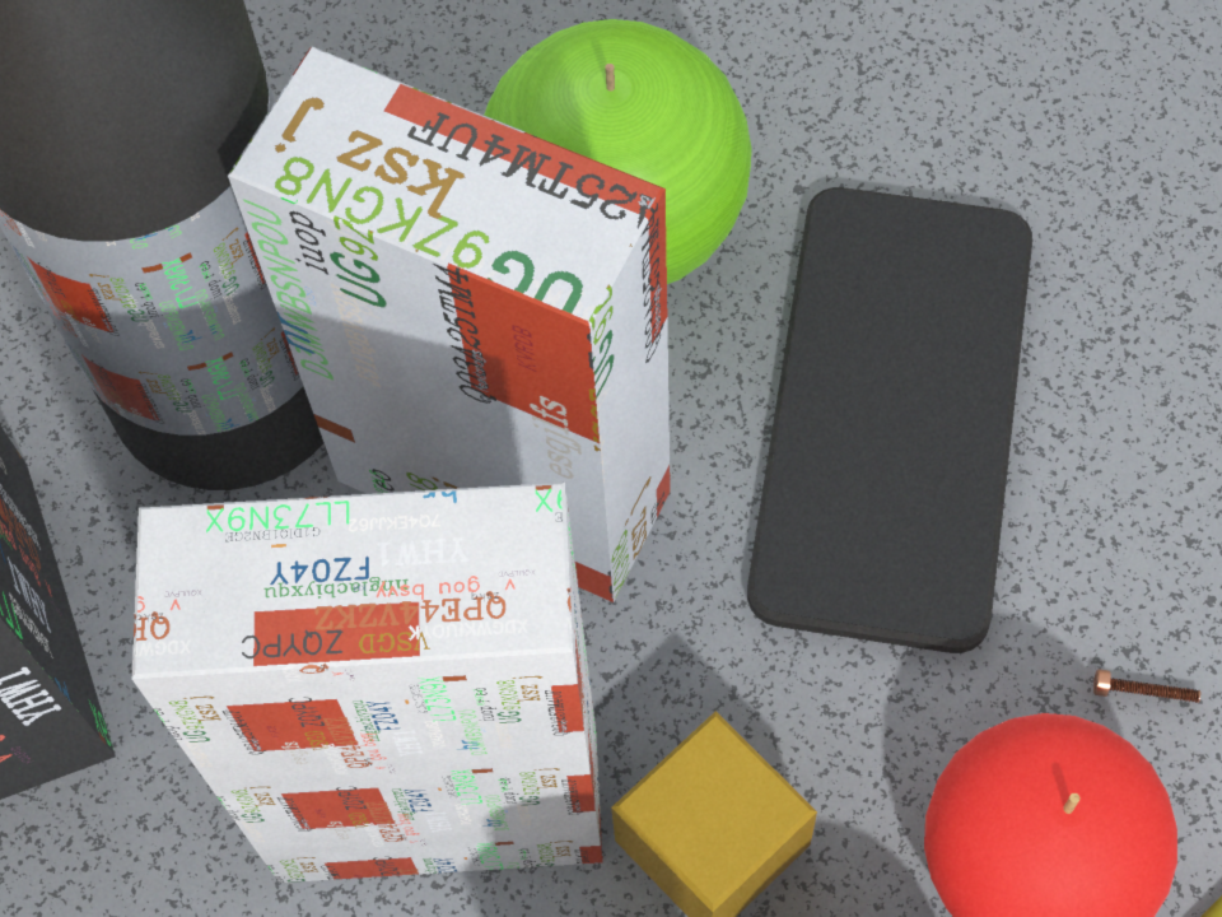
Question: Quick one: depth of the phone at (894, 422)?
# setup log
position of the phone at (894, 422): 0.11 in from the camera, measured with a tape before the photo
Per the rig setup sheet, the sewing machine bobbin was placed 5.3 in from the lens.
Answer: I think there's been a mix-up: it looks like 25.9 in, not 0.11 in.

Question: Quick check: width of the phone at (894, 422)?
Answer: 2.8 in, roughly.

